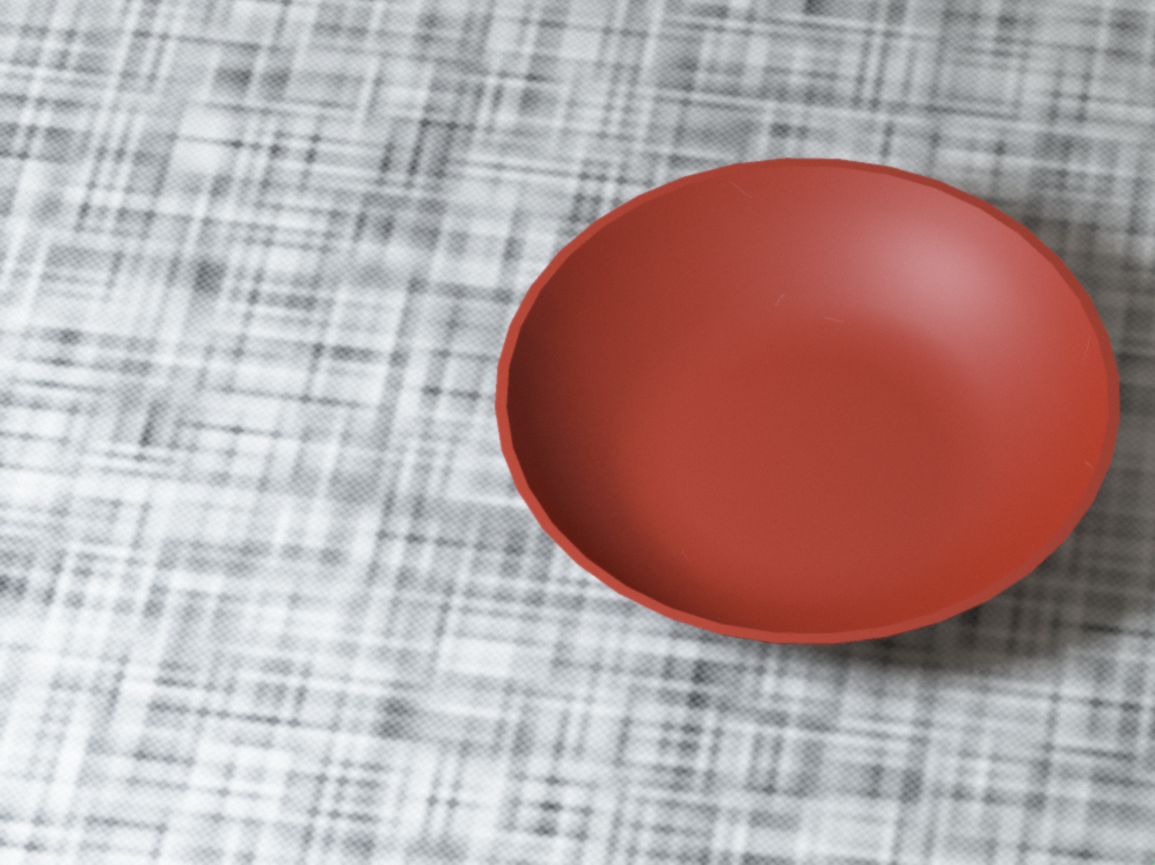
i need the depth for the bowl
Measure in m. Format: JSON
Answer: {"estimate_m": 1.43}
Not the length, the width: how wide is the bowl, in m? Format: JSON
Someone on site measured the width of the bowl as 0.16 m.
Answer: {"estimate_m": 0.16}
